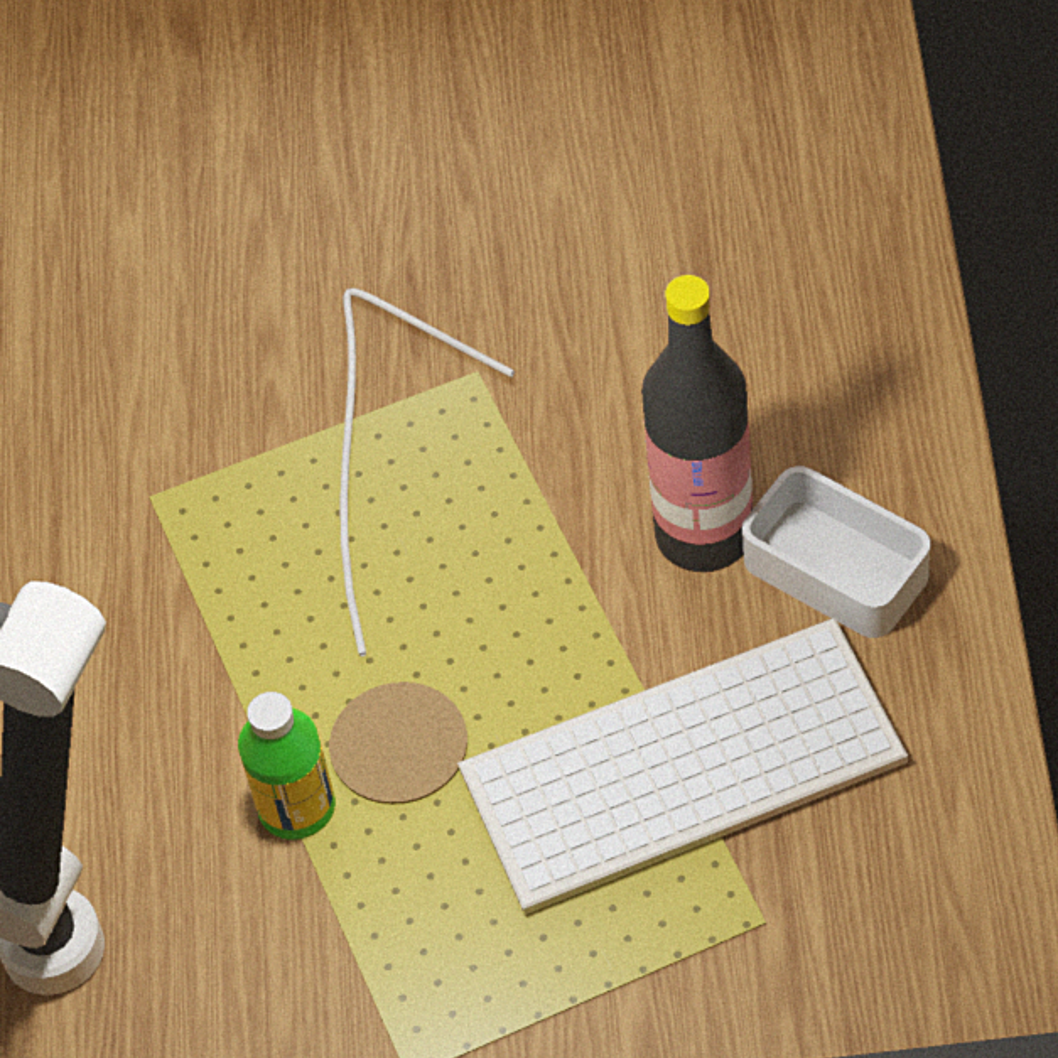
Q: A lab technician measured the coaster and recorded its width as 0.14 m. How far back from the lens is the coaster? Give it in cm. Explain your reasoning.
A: Real size ≈ 14.0 cm (as stated)
Endpoints: (329, 743), (466, 743)
Size in the image = 466 - 329 = 137 px
Focal length ≈ 3380 px
Depth = focal length * real size / size in the image = 3380 * 14.0 / 137 = 345.4 cm
